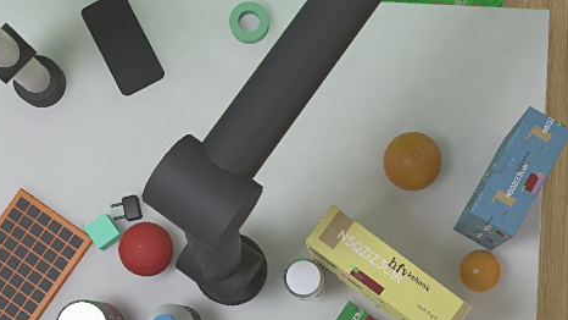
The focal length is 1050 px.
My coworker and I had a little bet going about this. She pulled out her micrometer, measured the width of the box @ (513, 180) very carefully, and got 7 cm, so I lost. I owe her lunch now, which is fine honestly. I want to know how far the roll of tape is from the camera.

Approx. 156 cm

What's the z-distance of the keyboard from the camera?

Approx. 155 cm

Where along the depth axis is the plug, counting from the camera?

Approx. 155 cm

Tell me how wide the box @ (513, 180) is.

7 cm

